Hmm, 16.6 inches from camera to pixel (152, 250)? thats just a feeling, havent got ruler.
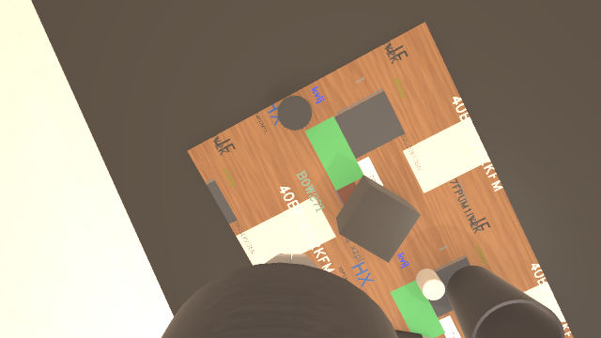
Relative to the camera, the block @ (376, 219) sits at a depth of 15.7 inches.
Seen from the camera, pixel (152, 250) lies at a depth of 18.7 inches.
